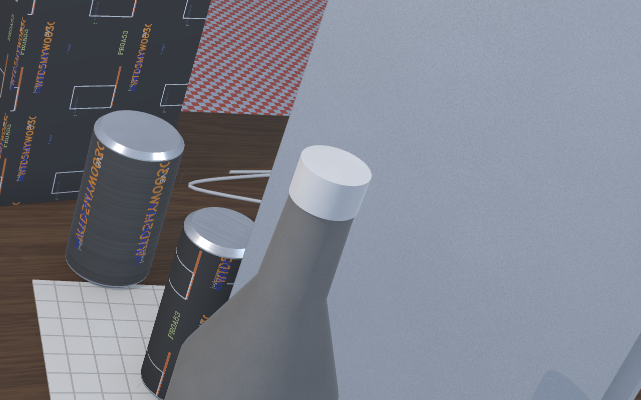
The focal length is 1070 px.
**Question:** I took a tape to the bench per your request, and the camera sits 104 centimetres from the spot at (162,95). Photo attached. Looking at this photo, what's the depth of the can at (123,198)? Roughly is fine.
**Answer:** 90 centimetres

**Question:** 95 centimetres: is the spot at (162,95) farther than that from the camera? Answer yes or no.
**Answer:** yes

